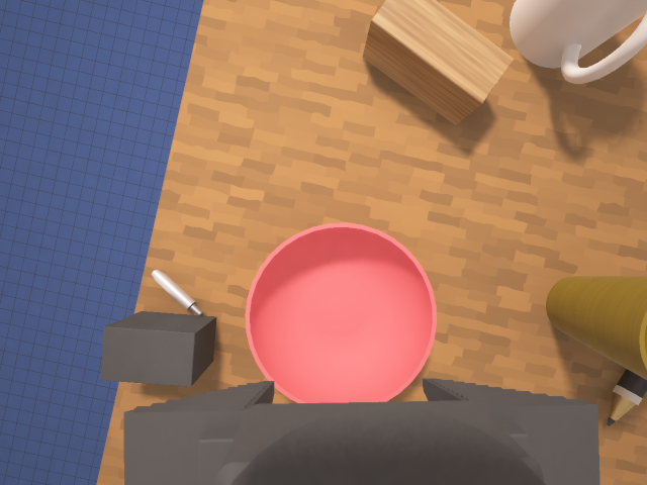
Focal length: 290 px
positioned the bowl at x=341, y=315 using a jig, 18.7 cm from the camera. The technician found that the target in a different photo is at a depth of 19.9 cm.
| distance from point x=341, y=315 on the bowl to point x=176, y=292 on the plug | 10.5 cm |
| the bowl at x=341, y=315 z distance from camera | 18.7 cm |
